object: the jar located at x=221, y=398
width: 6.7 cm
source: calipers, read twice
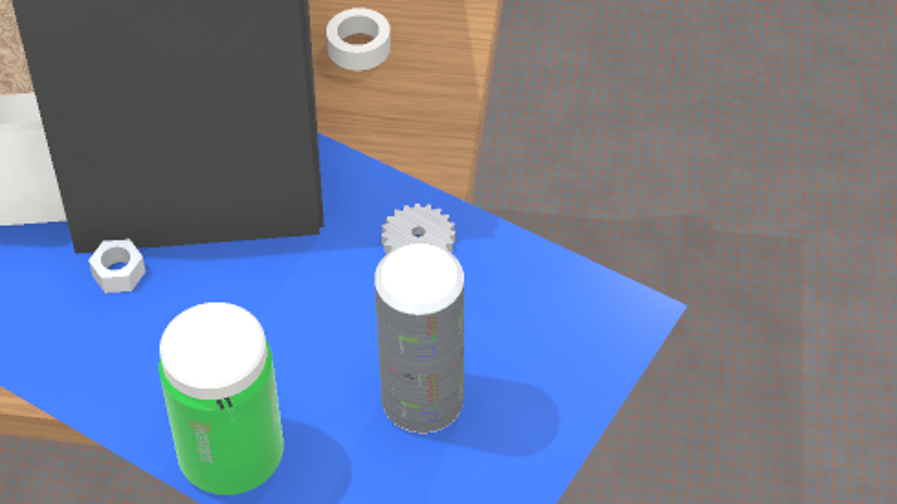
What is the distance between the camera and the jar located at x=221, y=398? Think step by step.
Physical size = 6.7 cm (as stated)
Opposite edges: (167, 405), (276, 391)
Apparent size = √((276 − 167)² + (405 − 391)²) = 110 px
Focal length ≈ 1800 px
Distance from the camera = focal length × physical size / apparent size = 1800 × 6.7 / 110 = 109.6 cm
